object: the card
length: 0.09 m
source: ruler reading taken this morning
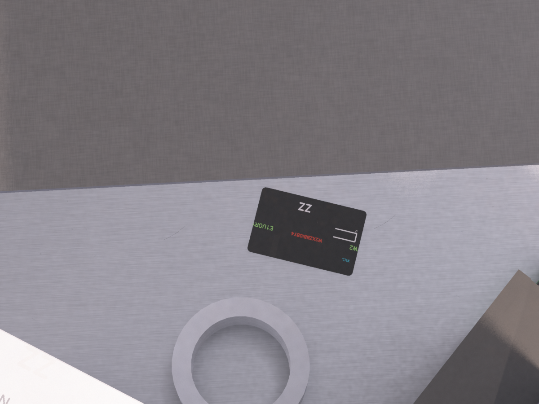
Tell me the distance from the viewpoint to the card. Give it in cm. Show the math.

True size = 9.0 cm (as stated)
Edge pixels: (254, 218), (359, 244)
Size in the image = √((359 - 254)² + (244 - 218)²) = 108 px
Focal length ≈ 1950 px
Depth = focal length · true size / size in the image = 1950 · 9.0 / 108 = 162.5 cm
